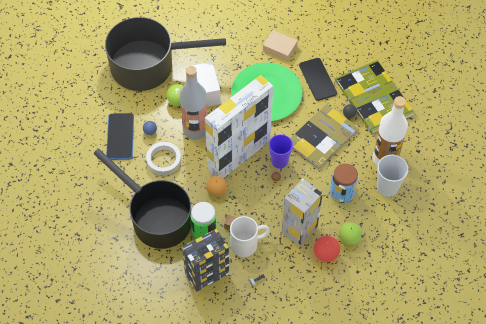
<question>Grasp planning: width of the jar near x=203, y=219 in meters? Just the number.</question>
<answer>0.07</answer>
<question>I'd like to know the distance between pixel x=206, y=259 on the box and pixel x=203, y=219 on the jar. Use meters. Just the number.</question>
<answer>0.15</answer>
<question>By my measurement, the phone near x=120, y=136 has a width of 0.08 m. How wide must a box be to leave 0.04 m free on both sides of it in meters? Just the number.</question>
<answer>0.16</answer>
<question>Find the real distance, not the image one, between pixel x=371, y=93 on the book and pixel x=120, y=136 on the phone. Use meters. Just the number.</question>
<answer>0.8</answer>
